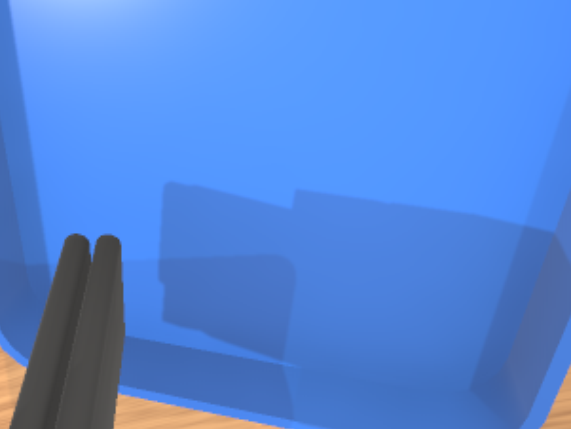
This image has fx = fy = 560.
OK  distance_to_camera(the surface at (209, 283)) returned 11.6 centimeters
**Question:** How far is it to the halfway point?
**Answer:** 5.8 centimeters

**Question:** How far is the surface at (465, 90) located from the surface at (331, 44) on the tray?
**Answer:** about 2.2 centimeters

